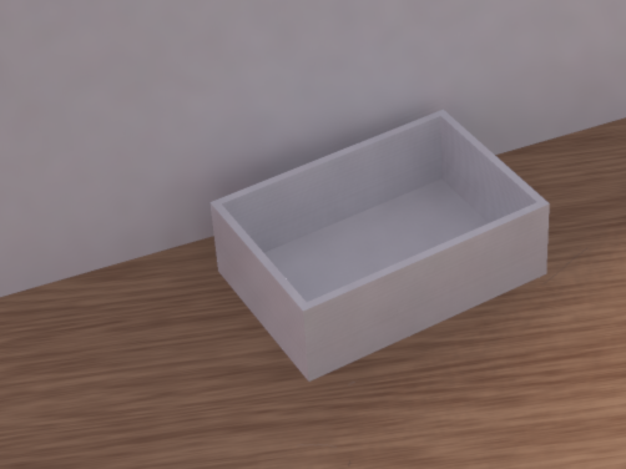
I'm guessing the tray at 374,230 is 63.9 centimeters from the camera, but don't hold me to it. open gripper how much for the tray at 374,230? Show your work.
Depth ≈ 68.5 cm
Edges: (344, 149), (425, 328)
Size in the image = sqrt((425 - 344)^2 + (328 - 149)^2) = 196 px
Focal length ≈ 1660 px
Physical size = depth * size in the image / focal length = 68.5 * 196 / 1660 = 8.1 cm
